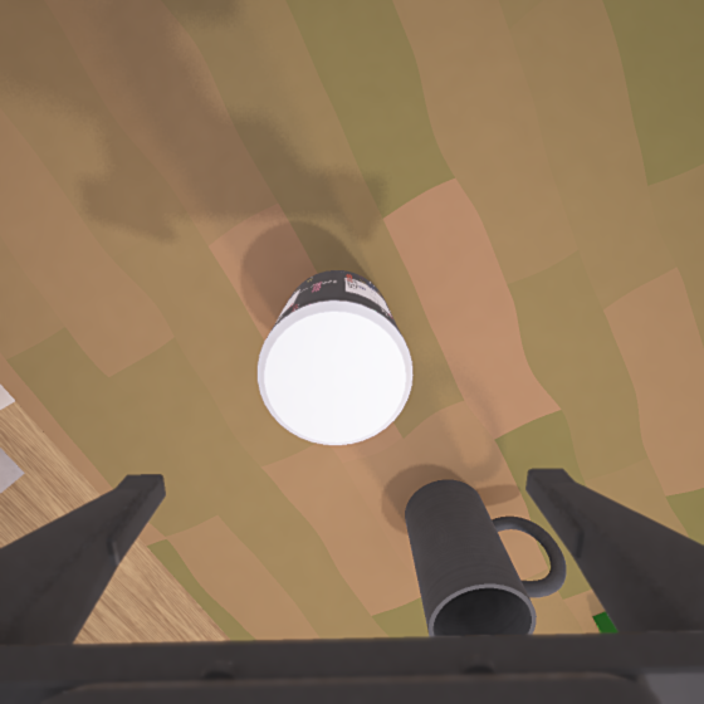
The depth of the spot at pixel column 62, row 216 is 0.274 metres.
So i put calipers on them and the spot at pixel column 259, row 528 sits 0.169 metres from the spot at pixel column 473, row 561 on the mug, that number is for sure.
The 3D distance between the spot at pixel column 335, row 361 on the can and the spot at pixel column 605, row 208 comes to 0.206 metres.
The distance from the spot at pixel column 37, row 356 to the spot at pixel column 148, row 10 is 0.22 metres.
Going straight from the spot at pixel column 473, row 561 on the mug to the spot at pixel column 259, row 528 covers 0.169 metres.
